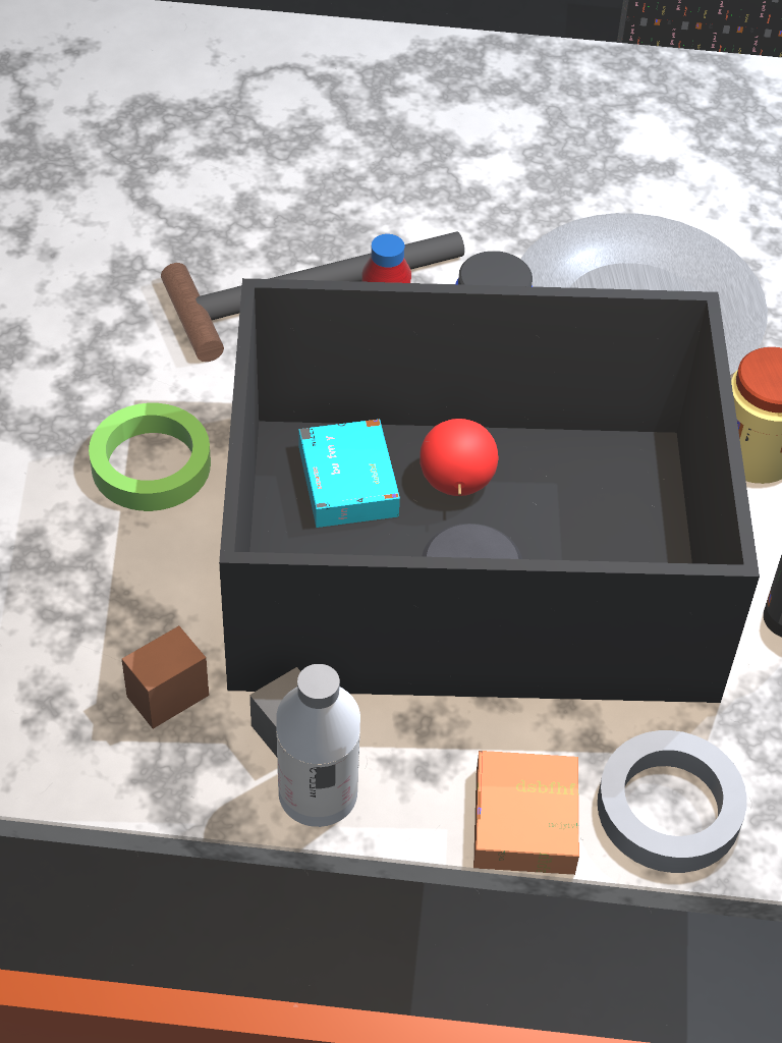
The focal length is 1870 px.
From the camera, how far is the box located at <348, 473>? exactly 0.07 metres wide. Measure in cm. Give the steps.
True span = 7.0 cm (as stated)
Opposite edges: (306, 478), (391, 467)
Span in pixels = √((391 − 306)² + (478 − 467)²) = 86 px
Distance = focal length × true span ÷ span in pixels = 1870 × 7.0 ÷ 86 = 152.2 cm
